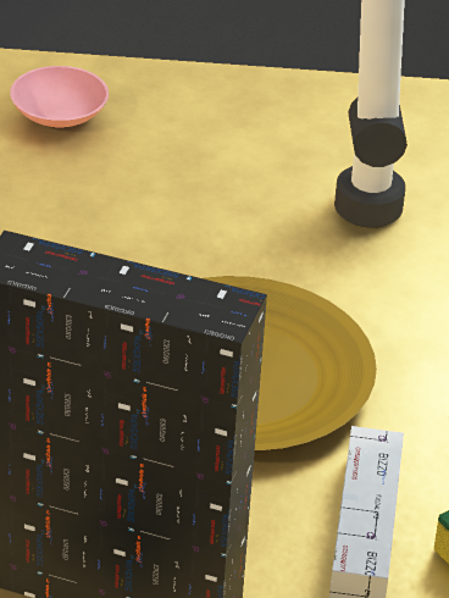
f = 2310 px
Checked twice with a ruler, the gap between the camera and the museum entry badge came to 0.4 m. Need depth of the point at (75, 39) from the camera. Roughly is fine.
The point at (75, 39) has a depth from the camera of 3.9 m.

